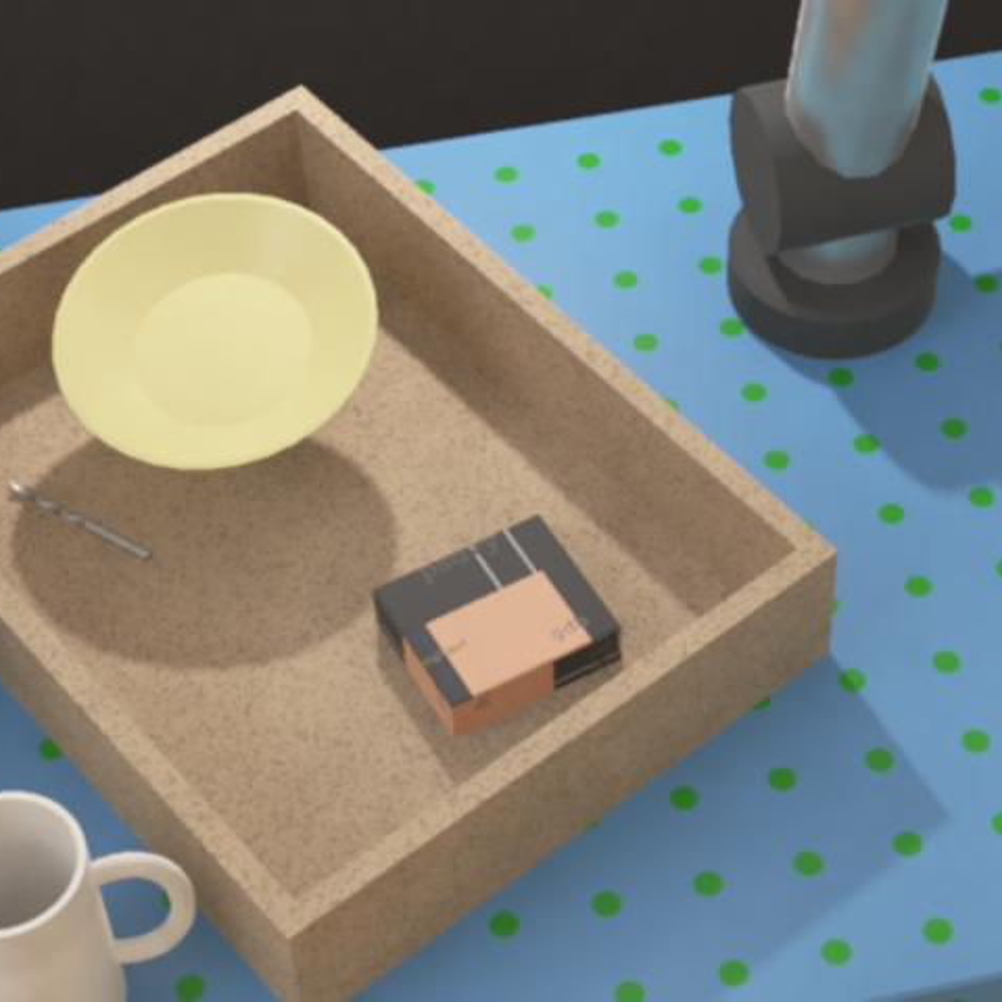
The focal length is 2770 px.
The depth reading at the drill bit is 132 cm.
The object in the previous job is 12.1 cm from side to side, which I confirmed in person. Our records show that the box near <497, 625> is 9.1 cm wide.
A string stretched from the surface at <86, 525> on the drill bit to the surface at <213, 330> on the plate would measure 11.1 cm.
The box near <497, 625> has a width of 9.1 cm.
